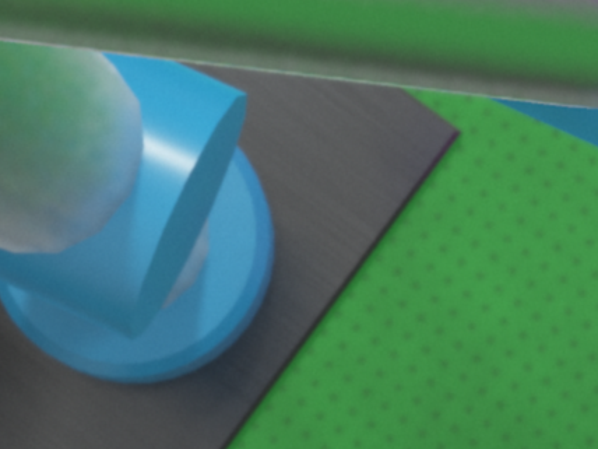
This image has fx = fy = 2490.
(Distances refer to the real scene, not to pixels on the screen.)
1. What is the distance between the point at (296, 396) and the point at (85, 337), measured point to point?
The point at (296, 396) and the point at (85, 337) are 984 mm apart.
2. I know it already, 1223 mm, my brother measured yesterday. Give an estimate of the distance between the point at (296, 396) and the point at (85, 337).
The distance from the point at (296, 396) to the point at (85, 337) is 1223 mm.
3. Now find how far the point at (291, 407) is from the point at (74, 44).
The point at (74, 44) and the point at (291, 407) are 1865 mm apart.
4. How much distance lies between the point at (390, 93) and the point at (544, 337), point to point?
From the point at (390, 93) to the point at (544, 337) it is 1185 mm.
